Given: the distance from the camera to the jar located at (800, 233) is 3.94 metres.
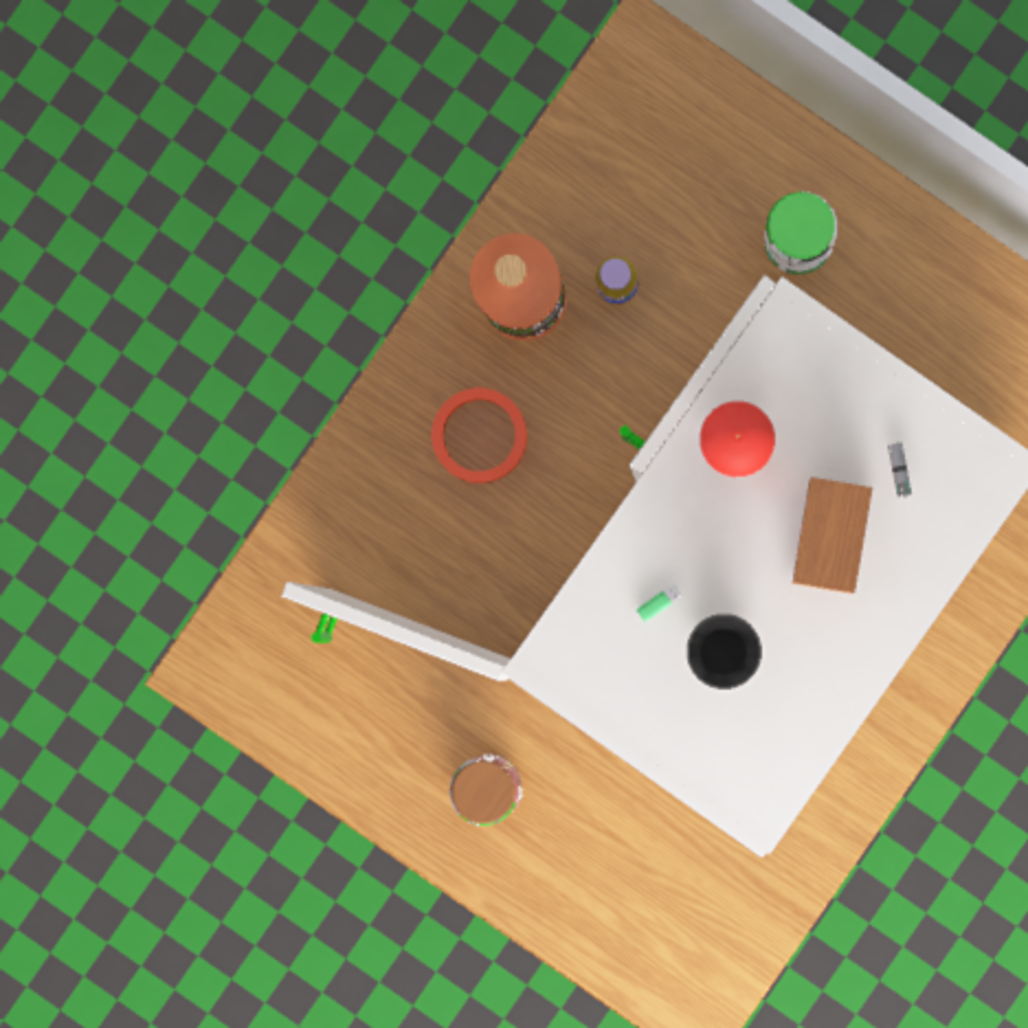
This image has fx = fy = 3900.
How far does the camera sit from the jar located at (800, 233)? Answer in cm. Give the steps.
Distance ~ 394.0 cm (your figure)
So the depth is 394.0 cm.
